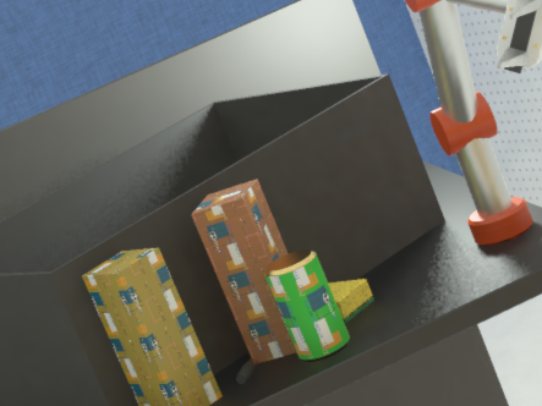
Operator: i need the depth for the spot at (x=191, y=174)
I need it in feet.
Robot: 9.3
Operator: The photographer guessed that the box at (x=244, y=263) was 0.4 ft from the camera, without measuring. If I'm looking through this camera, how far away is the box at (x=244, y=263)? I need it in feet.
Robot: 7.6
